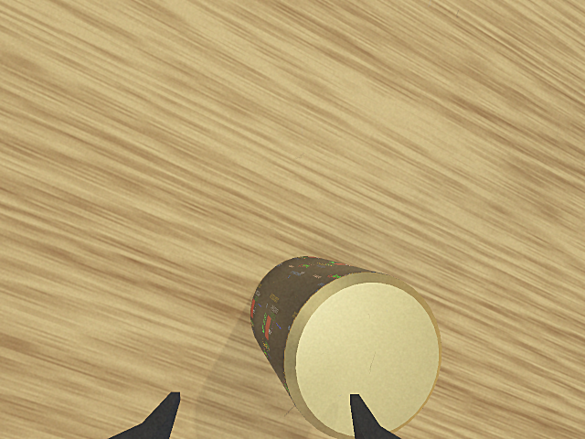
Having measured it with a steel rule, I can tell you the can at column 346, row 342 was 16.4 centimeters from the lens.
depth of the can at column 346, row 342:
16.4 centimeters
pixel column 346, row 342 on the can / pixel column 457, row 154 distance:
17.1 centimeters
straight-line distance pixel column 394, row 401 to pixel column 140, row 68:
20.6 centimeters
